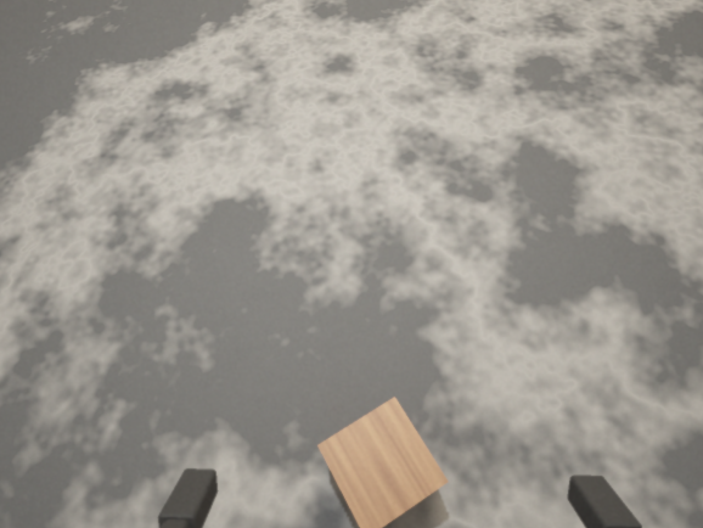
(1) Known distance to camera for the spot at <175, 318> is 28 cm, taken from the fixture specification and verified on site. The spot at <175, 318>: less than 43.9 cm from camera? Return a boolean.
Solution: true
